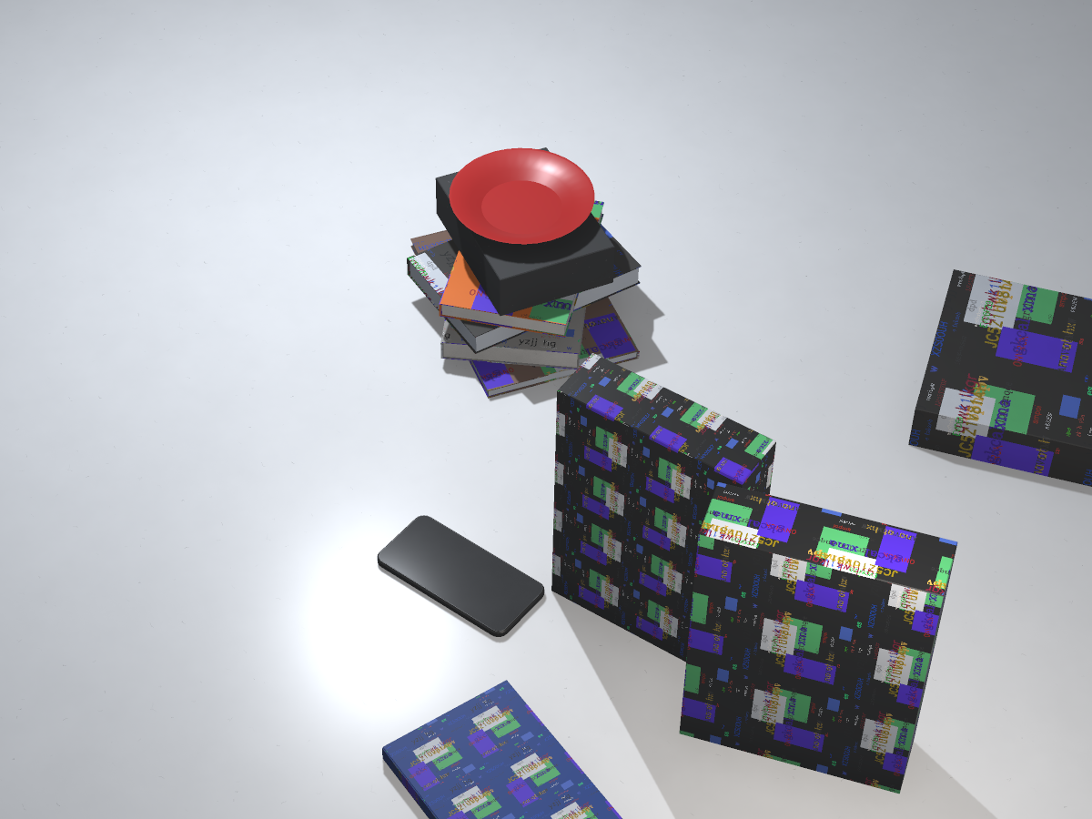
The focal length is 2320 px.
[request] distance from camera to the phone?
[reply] Somewhere near 2.12 m.
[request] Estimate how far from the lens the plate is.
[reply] About 2.31 m from the camera.
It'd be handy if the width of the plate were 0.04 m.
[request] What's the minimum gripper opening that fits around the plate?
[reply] Looks like 0.14 m.
